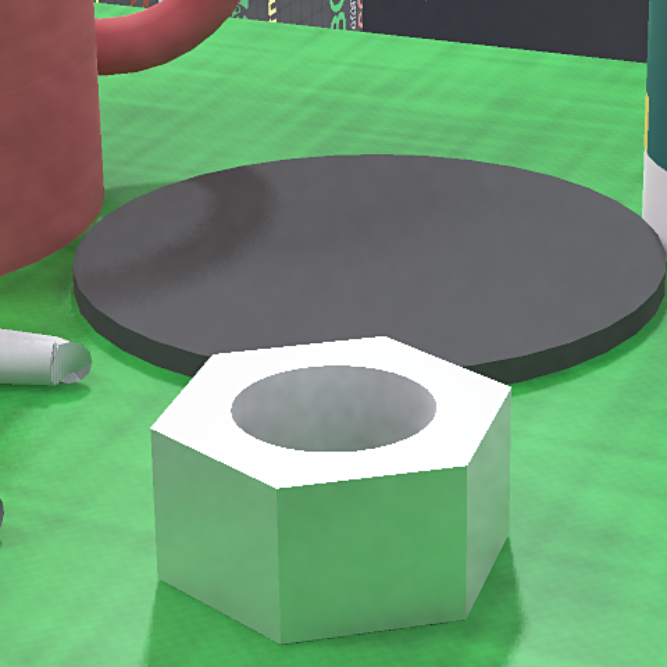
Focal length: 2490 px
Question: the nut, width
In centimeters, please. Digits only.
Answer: 4.3

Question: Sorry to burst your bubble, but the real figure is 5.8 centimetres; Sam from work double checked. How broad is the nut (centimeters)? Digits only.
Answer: 5.8

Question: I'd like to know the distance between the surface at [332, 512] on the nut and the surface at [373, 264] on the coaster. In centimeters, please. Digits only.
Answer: 14.5

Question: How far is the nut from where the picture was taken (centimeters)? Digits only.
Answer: 37.8

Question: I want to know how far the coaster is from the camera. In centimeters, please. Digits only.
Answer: 51.7

